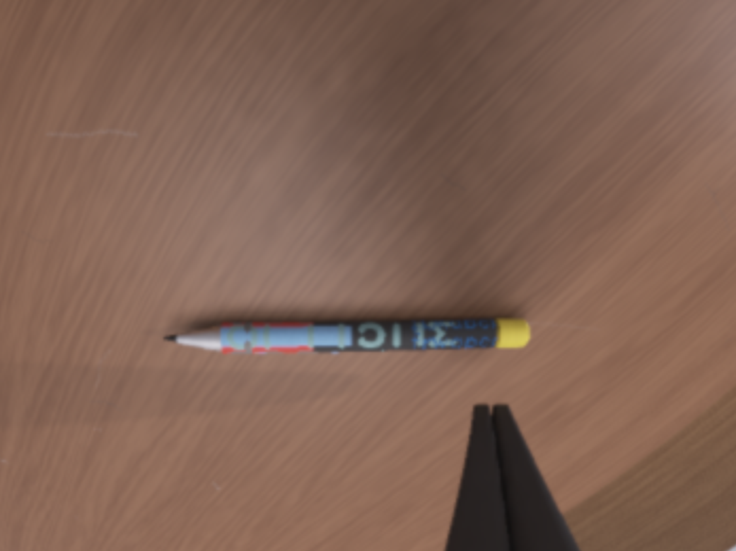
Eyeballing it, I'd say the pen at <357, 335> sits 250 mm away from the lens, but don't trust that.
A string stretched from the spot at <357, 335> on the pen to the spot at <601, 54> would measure 90 mm.
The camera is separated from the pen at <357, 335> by 127 mm.
